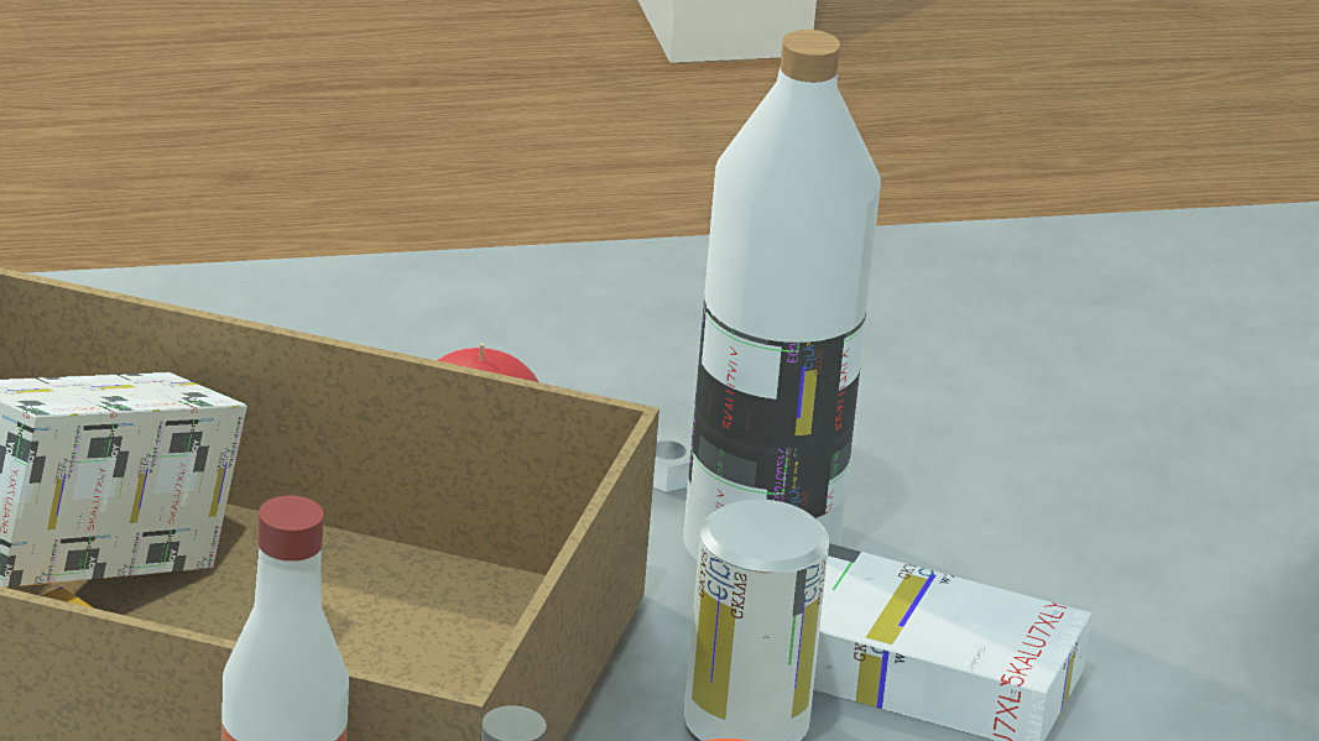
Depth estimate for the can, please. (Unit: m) 2.26
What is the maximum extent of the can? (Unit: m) 0.12
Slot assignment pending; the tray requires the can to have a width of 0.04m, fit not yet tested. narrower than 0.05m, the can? no
